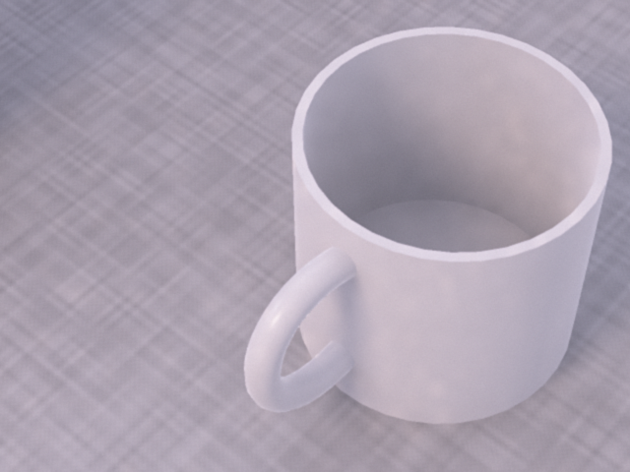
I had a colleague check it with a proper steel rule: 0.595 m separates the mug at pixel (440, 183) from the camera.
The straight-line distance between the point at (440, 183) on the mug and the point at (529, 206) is 0.041 m.
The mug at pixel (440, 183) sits 0.595 m from the camera.
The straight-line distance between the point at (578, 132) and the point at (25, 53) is 0.289 m.
